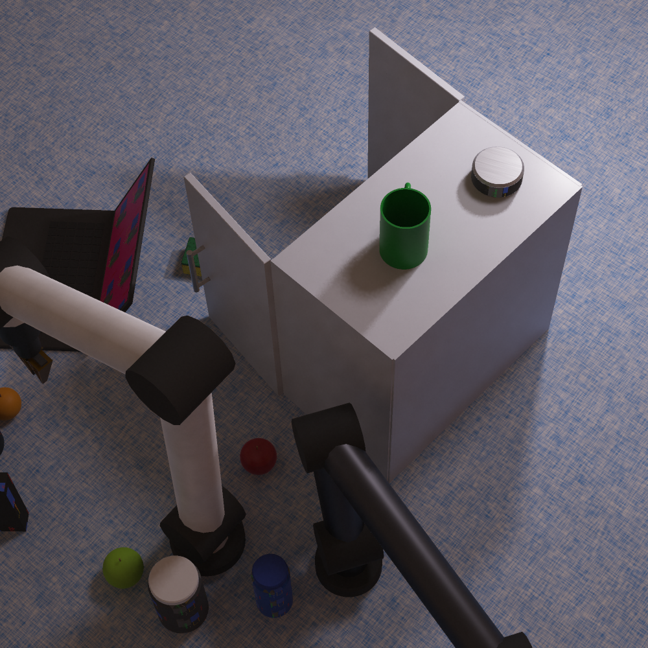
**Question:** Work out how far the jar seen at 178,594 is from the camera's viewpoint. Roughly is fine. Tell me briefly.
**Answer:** Depth: 2.1 metres.

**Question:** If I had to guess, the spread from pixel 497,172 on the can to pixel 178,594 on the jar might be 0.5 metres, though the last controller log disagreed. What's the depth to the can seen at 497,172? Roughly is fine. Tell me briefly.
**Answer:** Estimated at 2.2 metres.

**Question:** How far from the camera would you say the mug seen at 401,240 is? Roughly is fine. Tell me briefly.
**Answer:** Approximately 2 metres.

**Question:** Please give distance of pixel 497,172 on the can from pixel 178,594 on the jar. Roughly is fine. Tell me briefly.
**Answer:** About 0.9 metres.

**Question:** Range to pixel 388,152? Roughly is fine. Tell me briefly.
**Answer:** Roughly 2.6 metres from the viewpoint.

